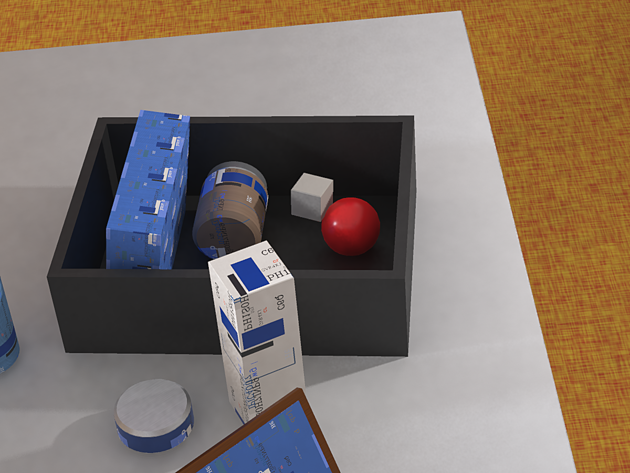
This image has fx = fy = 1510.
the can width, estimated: 0.3 ft
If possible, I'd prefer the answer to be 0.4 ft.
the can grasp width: 0.3 ft
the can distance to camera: 5.3 ft
